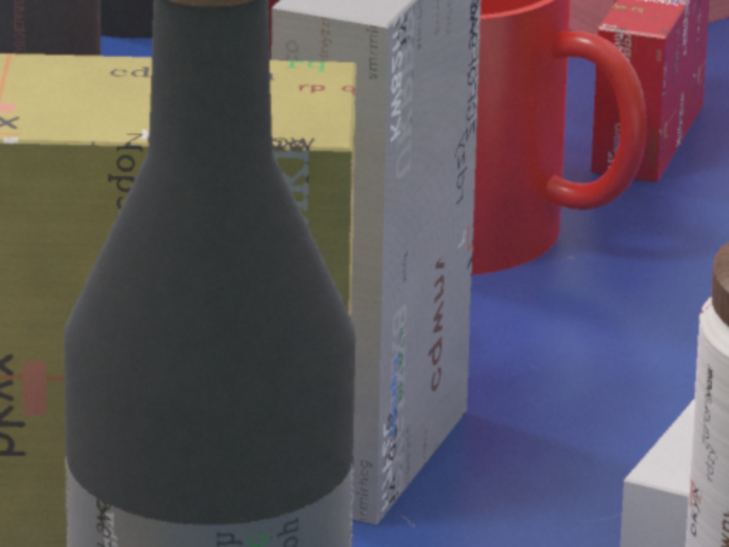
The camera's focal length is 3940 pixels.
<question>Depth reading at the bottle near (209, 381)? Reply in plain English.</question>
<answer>The depth is 994 millimetres.</answer>
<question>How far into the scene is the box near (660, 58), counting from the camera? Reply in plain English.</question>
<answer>Approximately 1531 millimetres.</answer>
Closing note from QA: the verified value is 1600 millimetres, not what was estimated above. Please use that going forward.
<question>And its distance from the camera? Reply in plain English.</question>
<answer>The camera is 1600 millimetres from the box near (660, 58).</answer>
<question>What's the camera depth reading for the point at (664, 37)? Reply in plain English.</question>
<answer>1596 millimetres from the camera.</answer>
